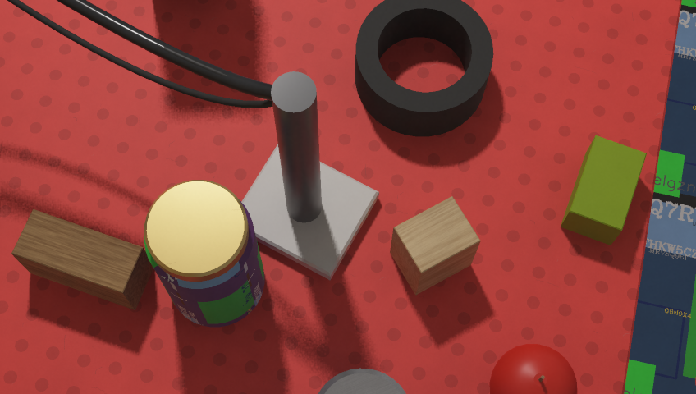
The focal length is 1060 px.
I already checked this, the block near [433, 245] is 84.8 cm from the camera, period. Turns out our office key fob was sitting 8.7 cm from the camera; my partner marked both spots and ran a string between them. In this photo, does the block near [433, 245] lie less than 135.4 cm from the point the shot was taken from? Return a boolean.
True
